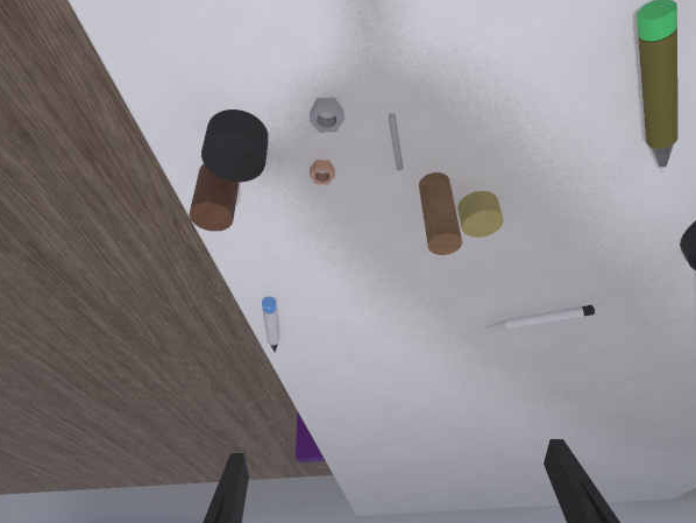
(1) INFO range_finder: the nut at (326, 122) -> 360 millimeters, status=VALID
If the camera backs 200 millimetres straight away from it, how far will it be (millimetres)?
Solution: 560 millimetres
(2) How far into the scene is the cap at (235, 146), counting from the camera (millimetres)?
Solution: Roughly 348 millimetres
